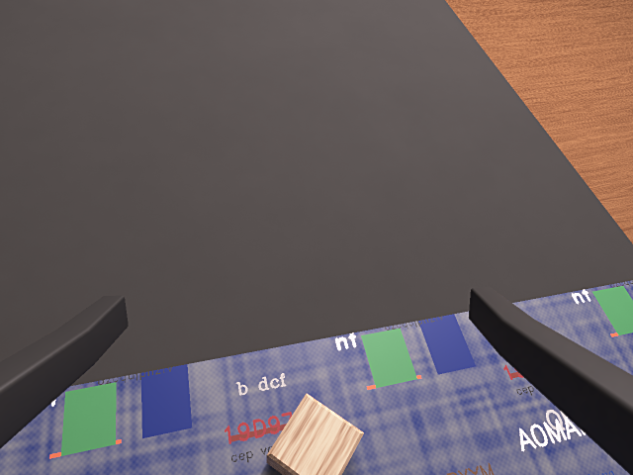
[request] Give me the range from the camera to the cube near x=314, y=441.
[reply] ~19.2 cm
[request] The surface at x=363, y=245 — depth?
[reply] ~28.8 cm
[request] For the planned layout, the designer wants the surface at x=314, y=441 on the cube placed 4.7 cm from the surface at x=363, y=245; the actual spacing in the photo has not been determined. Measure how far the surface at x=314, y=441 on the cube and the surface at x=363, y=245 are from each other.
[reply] ~13.1 cm
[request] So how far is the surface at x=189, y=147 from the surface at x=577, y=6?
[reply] ~253.9 cm
